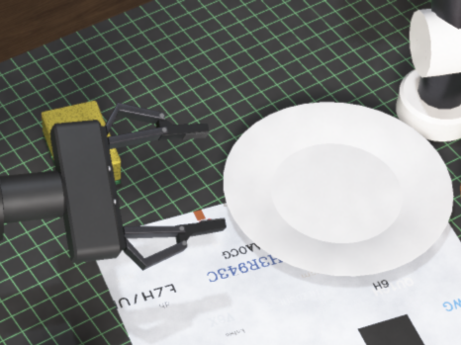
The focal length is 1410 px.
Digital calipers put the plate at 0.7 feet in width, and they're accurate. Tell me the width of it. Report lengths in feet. 0.7 feet
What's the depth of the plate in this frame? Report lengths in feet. 4.4 feet
